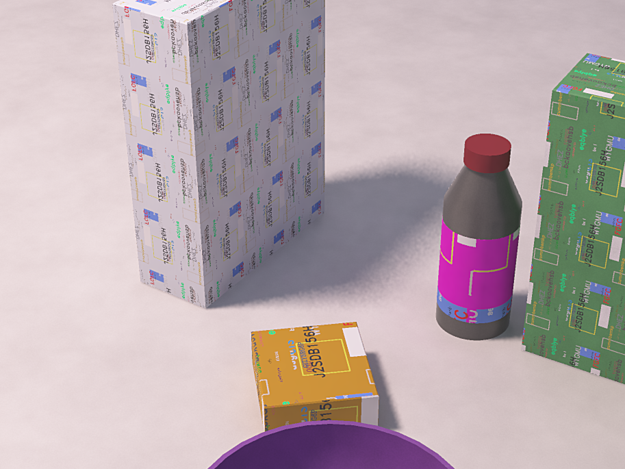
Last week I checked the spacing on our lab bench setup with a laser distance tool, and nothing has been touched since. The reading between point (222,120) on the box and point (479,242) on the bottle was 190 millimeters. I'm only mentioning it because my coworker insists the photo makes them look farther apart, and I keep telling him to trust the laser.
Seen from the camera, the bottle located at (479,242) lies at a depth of 763 millimeters.
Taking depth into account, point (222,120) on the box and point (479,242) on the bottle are 190 millimeters apart.
